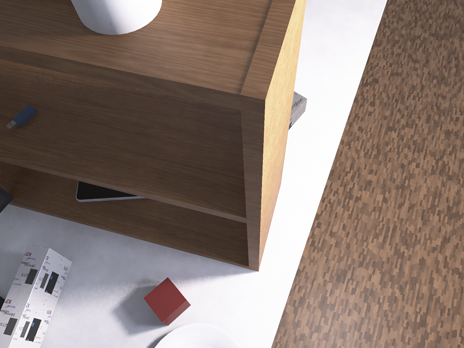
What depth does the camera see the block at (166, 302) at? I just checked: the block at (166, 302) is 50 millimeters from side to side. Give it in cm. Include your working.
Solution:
Real span: about 5.0 cm (from the question)
Opposite edges: (154, 312), (179, 291)
Apparent span = sqrt((179 - 154)^2 + (312 - 291)^2) = 33 px
Focal length: about 400 px
Distance = focal length * real span / apparent span = 400 * 5.0 / 33 = 60.6 cm
